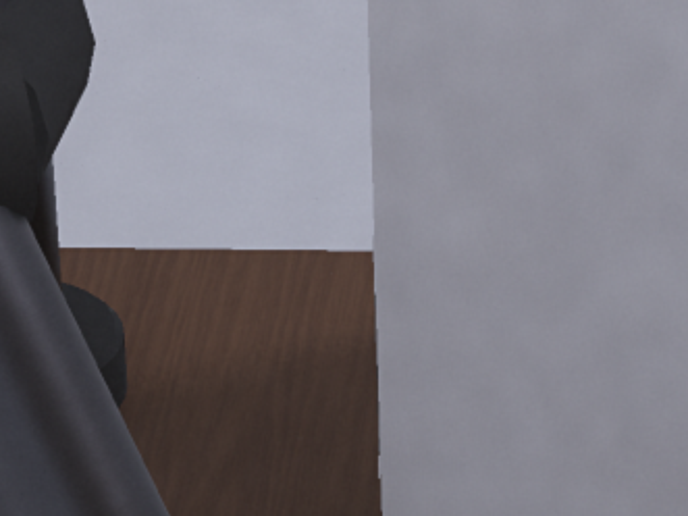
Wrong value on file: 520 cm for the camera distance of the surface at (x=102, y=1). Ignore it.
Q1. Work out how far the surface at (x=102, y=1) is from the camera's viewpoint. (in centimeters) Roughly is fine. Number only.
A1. 394

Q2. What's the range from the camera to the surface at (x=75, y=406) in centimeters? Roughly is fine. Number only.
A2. 112

